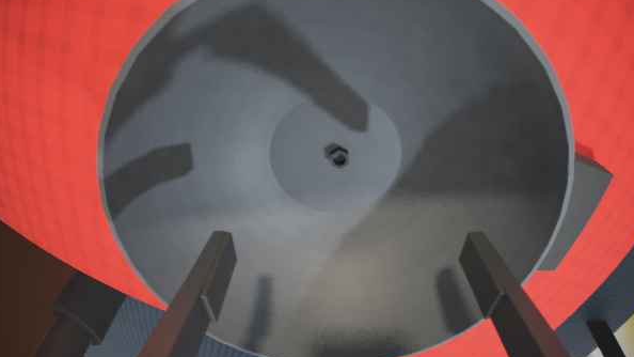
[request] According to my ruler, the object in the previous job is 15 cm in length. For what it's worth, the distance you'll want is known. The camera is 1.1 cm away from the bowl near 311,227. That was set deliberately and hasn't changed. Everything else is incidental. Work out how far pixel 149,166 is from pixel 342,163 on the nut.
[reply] Roughly 9.6 cm
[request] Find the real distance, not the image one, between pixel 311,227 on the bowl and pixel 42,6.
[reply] Roughly 24 cm
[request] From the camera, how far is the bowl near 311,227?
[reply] I think there's been a mix-up: it looks like 18.1 cm, not 1.1 cm.
